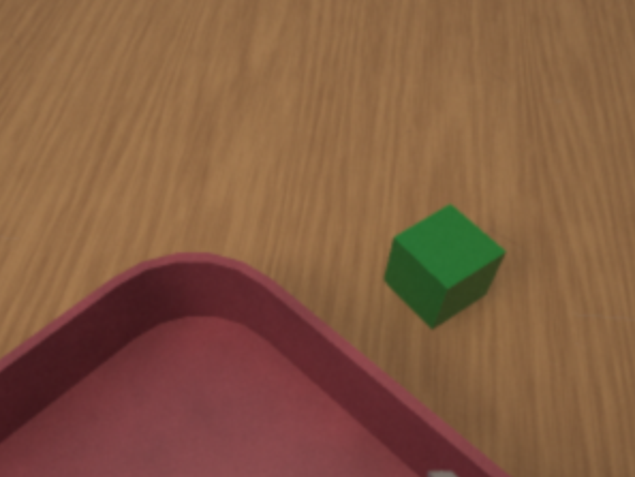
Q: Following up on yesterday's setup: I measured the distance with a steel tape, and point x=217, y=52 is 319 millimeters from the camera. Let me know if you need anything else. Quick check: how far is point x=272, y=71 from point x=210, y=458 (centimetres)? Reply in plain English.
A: I get 18.5 centimetres.
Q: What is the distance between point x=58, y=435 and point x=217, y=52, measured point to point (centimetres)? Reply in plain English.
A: It comes to 19.7 centimetres.
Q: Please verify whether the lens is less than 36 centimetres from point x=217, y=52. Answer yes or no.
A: Yes
